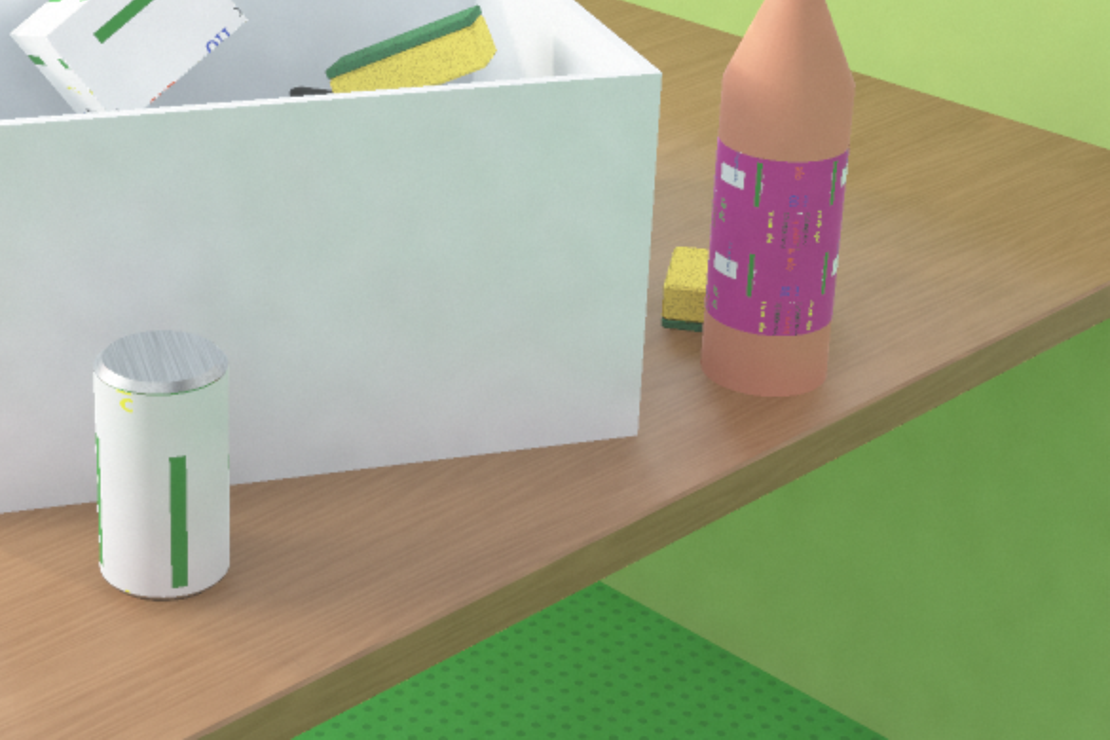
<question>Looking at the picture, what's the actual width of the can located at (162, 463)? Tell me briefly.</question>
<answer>6.5 cm wide.</answer>
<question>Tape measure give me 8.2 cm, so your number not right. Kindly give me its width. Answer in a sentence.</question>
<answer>I'll go with the given 8.2 cm.</answer>
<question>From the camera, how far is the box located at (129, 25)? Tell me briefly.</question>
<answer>158.7 cm from the camera.</answer>
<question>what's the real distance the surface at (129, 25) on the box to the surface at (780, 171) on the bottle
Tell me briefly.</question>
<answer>47.7 cm</answer>
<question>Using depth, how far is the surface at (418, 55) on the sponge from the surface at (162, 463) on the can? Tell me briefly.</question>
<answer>Straight line: 41.6 cm.</answer>
